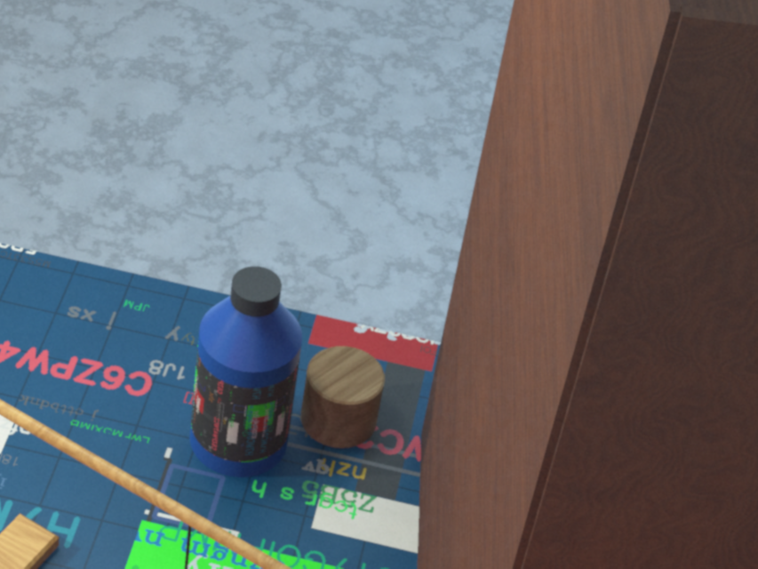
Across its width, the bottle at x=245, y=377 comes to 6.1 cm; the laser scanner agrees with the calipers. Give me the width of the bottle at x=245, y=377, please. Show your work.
Actual span = 6.1 cm (from the question)
Answer: 6.1 cm
